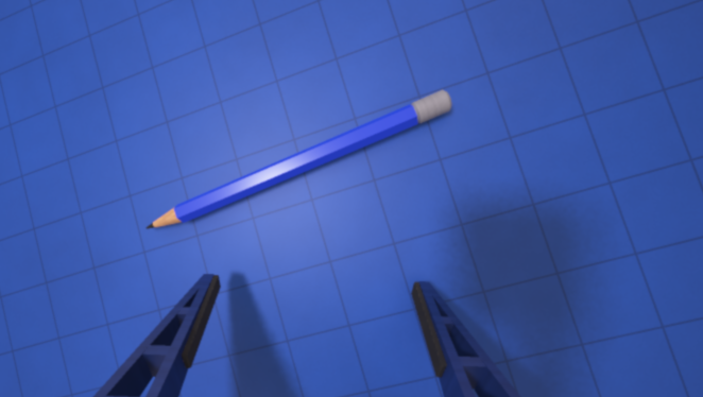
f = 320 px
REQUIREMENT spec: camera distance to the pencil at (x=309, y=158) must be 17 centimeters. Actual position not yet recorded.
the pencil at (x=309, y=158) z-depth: 13 centimeters.
